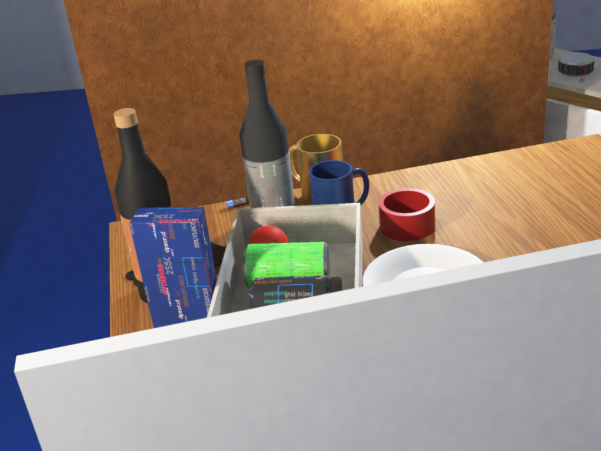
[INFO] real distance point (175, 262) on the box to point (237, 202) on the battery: 38 cm
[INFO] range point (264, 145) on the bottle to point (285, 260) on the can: 21 cm
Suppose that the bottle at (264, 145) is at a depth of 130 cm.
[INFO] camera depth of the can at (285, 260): 120 cm
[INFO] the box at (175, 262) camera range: 114 cm
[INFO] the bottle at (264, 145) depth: 130 cm
